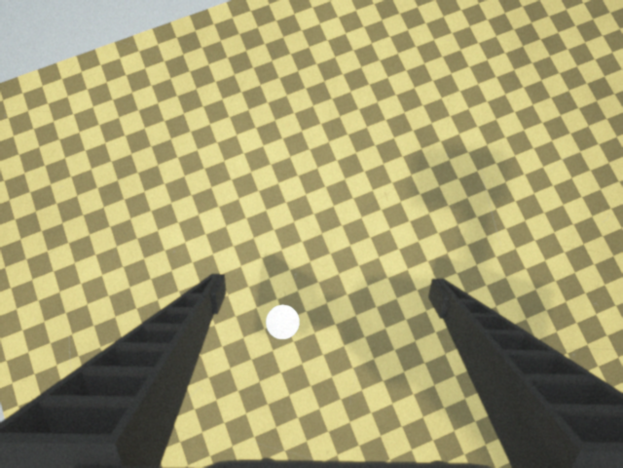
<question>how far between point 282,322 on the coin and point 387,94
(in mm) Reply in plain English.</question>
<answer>About 159 millimeters.</answer>
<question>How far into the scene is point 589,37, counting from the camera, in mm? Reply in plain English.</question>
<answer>Roughly 227 millimeters.</answer>
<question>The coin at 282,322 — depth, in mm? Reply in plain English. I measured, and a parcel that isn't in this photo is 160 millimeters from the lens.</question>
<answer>Close to 199 millimeters.</answer>
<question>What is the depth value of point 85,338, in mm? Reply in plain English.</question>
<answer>199 millimeters.</answer>
